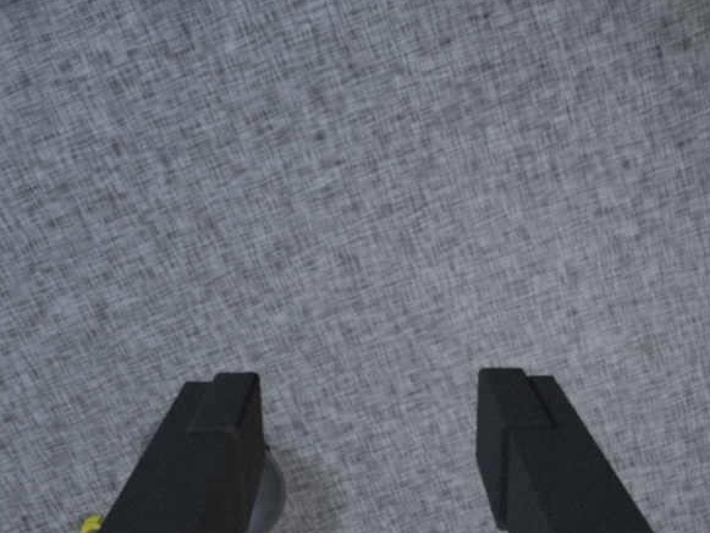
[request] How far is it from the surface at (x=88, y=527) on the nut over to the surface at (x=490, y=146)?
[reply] Approximately 13 inches
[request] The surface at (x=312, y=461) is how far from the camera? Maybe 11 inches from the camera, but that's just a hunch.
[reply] Approximately 16 inches
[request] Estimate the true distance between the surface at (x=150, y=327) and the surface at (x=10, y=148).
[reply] Approximately 5 inches
